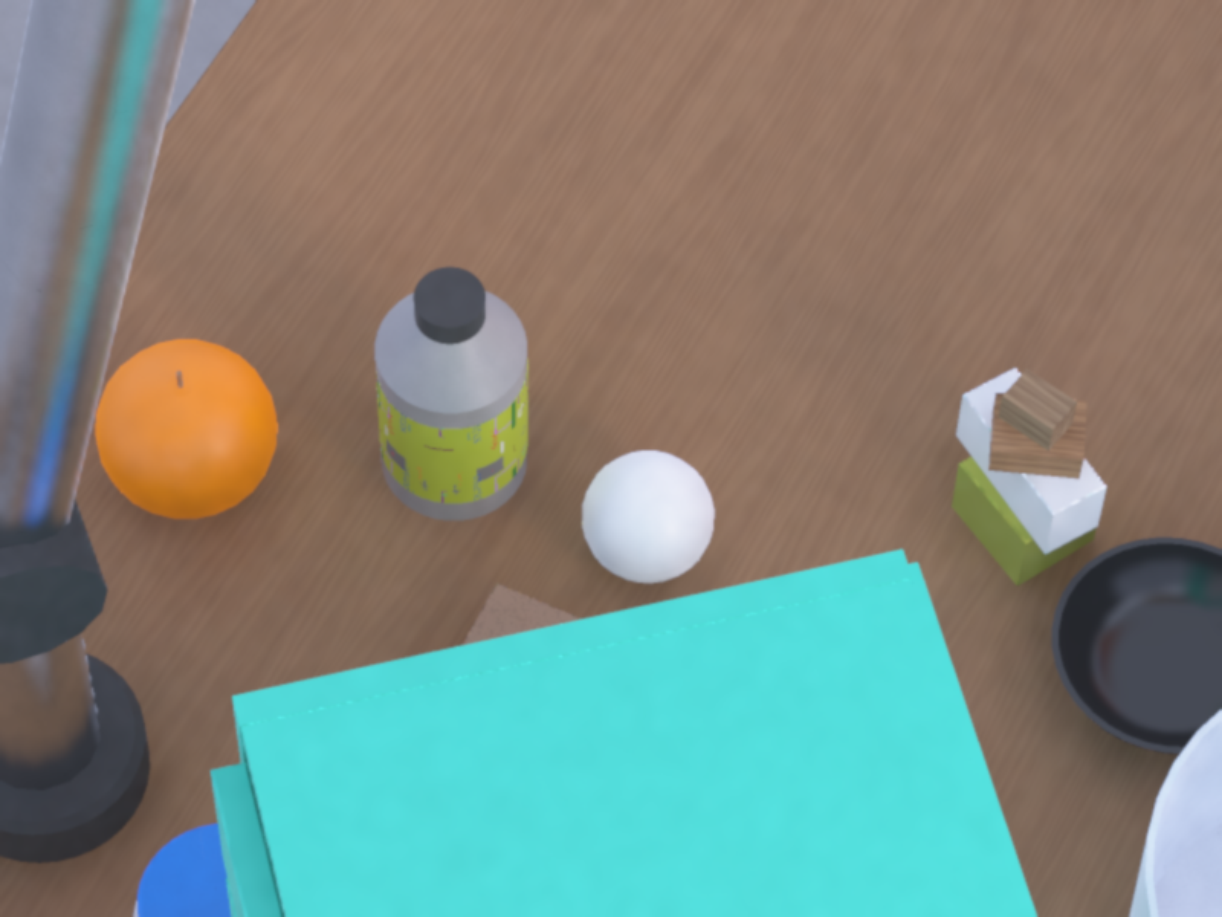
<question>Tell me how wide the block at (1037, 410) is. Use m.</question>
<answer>0.03 metres</answer>
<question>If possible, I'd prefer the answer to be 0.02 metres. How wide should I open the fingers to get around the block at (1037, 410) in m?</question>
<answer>0.03 metres</answer>
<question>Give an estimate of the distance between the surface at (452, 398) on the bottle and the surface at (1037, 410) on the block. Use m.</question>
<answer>0.24 metres</answer>
